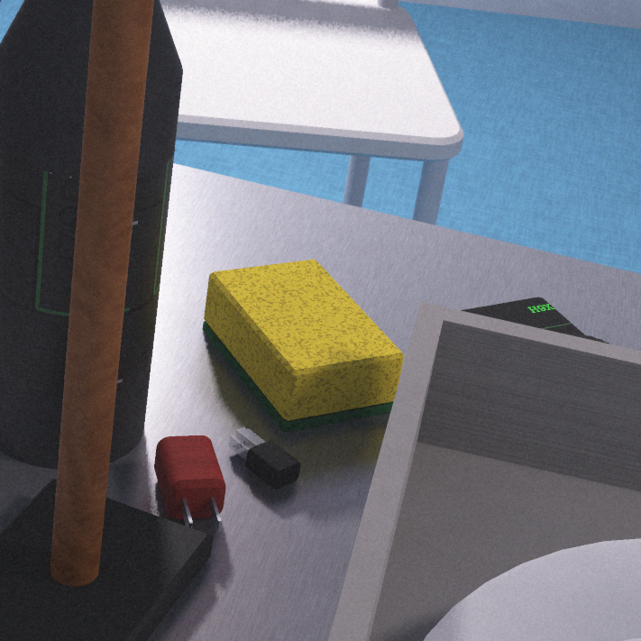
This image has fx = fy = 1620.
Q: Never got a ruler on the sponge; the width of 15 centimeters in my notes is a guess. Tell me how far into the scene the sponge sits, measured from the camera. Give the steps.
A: Physical span ≈ 7.2 cm
Edges: (246, 385), (353, 300)
Apparent span = √((353 − 246)² + (385 − 300)²) = 137 px
Depth = focal length × physical span ÷ apparent span = 1620 × 7.2 ÷ 137 = 85.1 cm
